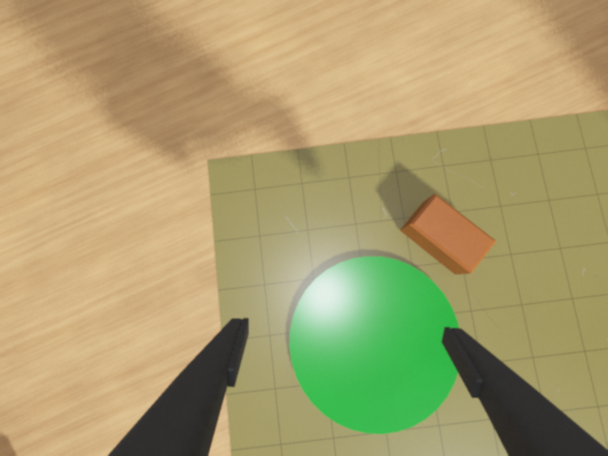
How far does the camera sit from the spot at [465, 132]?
217 millimeters
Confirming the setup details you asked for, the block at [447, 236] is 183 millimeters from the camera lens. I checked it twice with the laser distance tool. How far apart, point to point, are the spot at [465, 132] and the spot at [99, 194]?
230 millimeters
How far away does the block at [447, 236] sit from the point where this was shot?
183 millimeters
